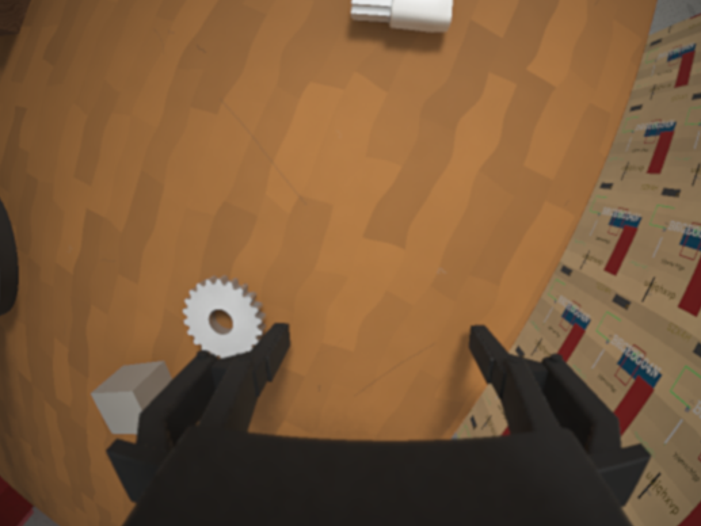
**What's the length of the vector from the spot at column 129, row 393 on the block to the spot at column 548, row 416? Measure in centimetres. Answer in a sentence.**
The Euclidean distance from the spot at column 129, row 393 on the block to the spot at column 548, row 416 measures 16 centimeters.

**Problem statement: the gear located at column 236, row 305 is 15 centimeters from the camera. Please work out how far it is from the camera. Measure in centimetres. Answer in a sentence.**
The camera is separated from the gear located at column 236, row 305 by 15 centimeters.

